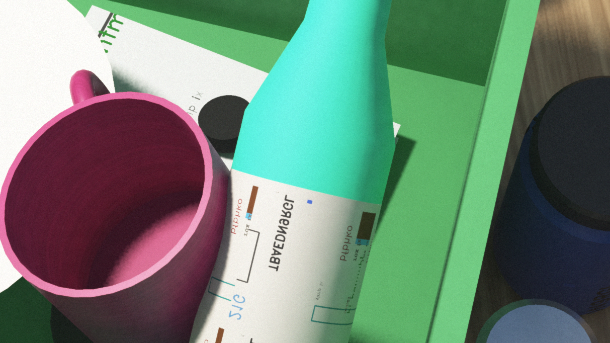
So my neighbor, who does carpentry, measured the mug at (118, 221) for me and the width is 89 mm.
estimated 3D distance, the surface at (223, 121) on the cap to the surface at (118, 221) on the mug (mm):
121
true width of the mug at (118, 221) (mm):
89
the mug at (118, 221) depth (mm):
641
